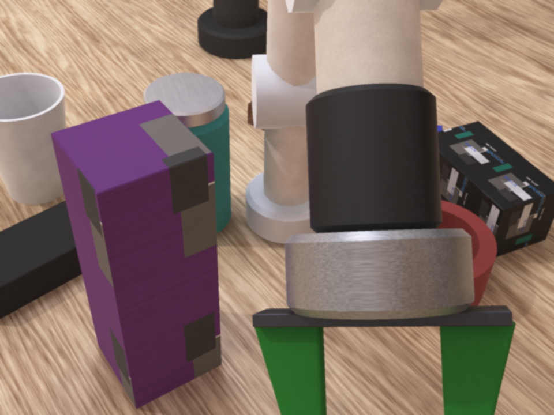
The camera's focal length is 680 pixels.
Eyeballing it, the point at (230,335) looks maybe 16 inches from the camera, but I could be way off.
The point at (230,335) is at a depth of 21.4 inches.
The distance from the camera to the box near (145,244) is 15.8 inches.
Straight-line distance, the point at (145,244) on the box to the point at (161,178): 1.8 inches.
